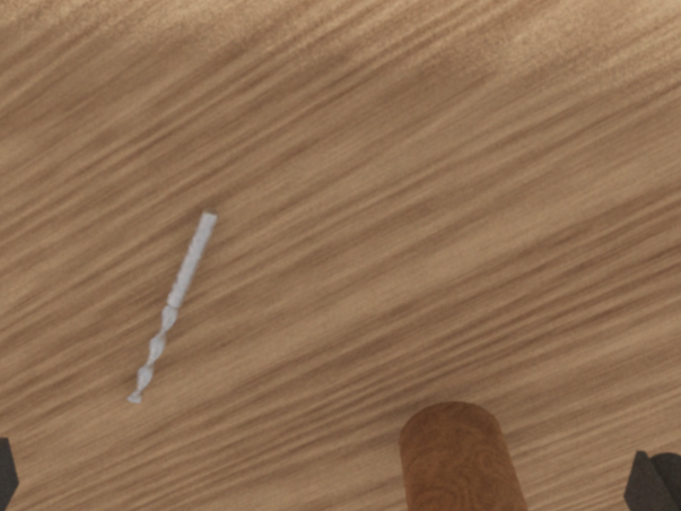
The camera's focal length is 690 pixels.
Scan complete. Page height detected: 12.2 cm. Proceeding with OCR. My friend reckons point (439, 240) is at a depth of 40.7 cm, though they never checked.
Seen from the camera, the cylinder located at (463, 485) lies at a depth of 15.6 cm.
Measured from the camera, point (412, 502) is 16.3 cm away.
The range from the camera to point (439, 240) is 15.9 cm.
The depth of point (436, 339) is 17.2 cm.
